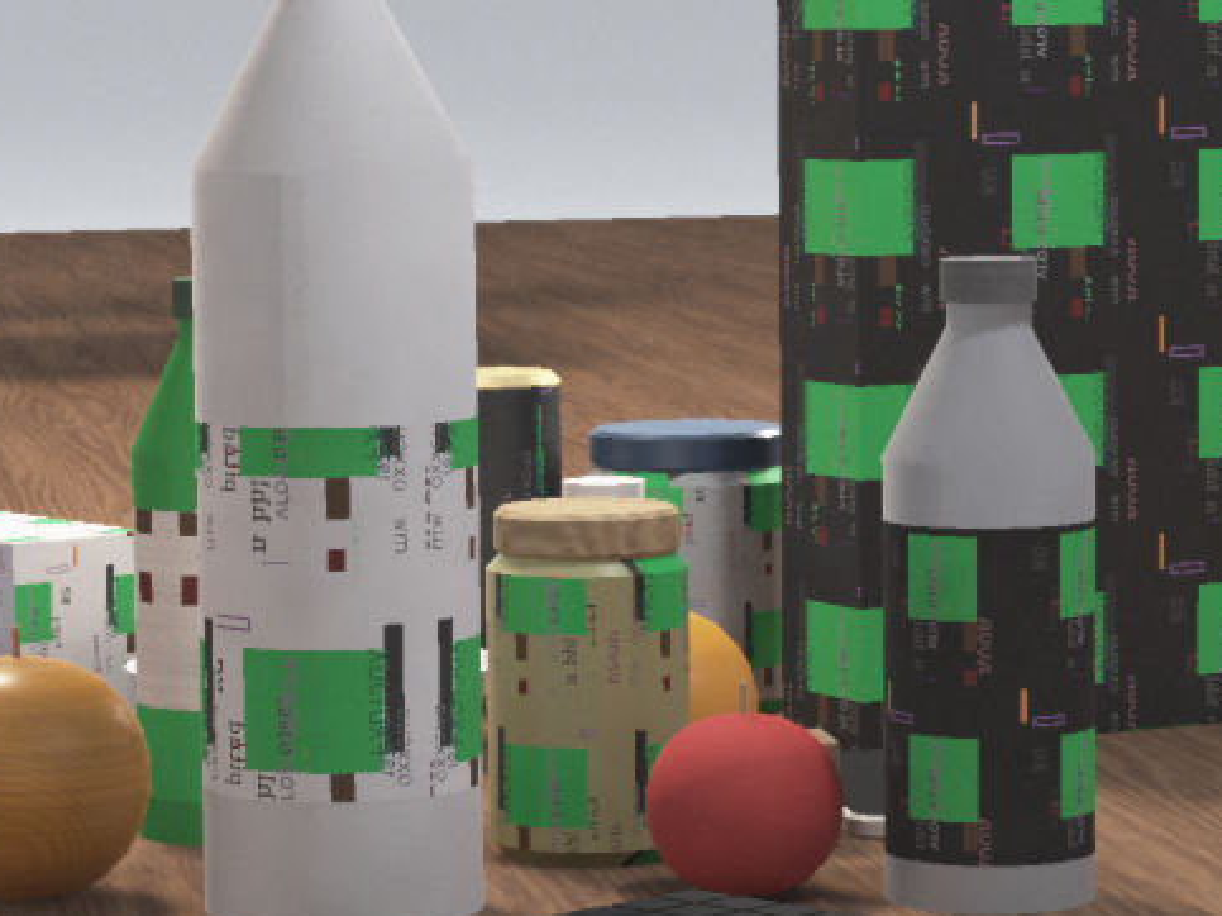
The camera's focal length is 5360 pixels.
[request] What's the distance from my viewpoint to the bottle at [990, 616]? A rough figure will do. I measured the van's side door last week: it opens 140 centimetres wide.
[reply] Approximately 164 centimetres
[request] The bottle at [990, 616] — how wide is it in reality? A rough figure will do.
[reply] Approximately 6 centimetres
